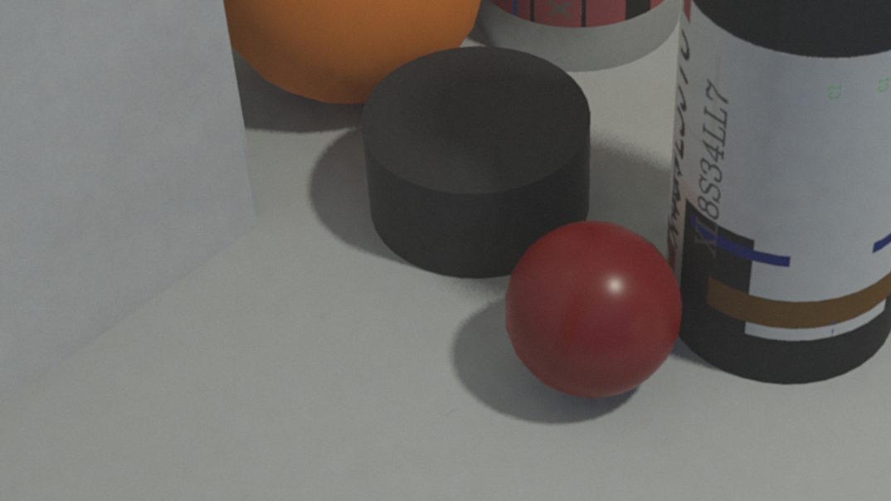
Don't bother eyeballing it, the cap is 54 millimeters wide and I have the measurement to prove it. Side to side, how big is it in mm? 54
